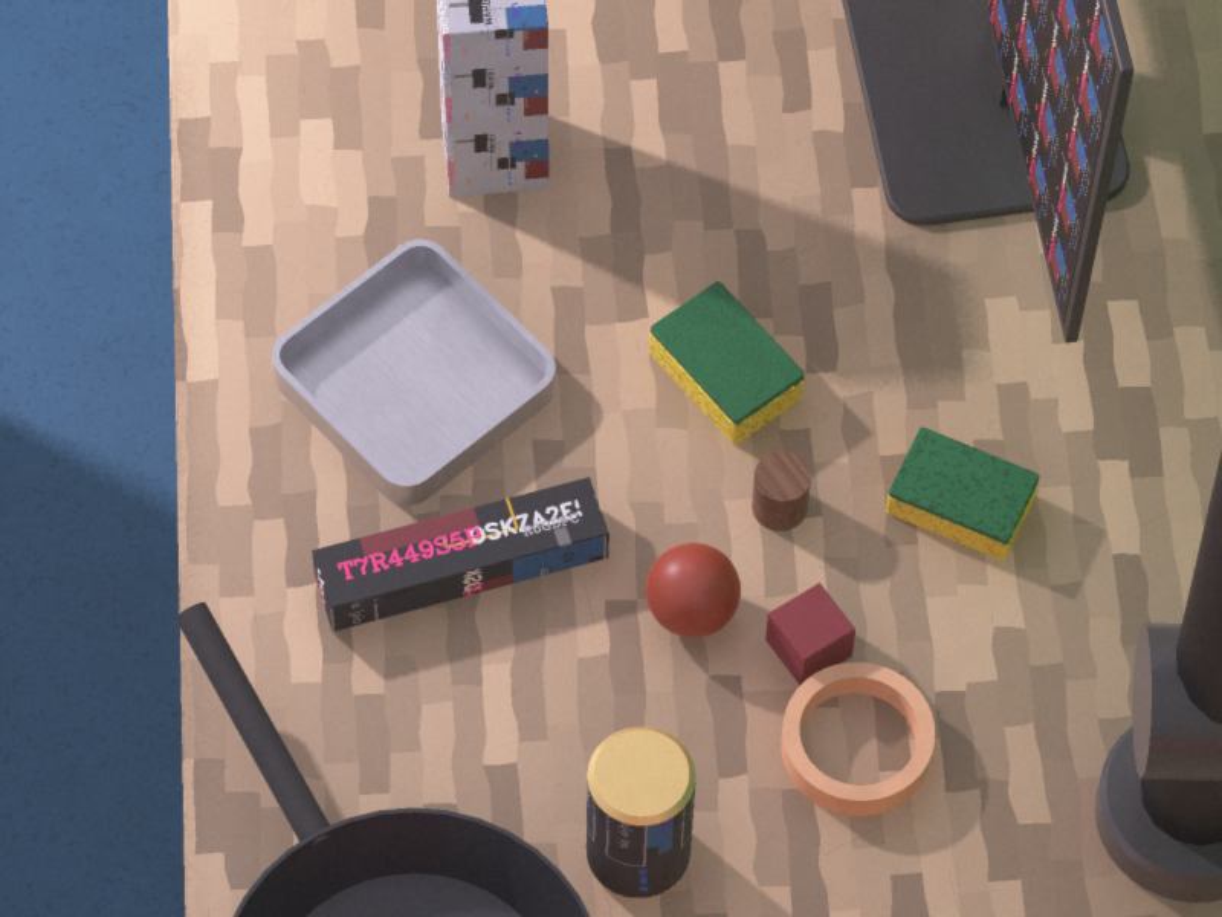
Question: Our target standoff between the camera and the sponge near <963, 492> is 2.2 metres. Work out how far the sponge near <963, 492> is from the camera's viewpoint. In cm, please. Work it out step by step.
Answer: True span ≈ 8.8 cm
Endpoints: (900, 467), (1024, 519)
Span in the image = √((1024 − 900)² + (519 − 467)²) = 134 px
Focal length ≈ 4420 px
Depth = focal length × true span ÷ span in the image = 4420 × 8.8 ÷ 134 = 290.3 cm
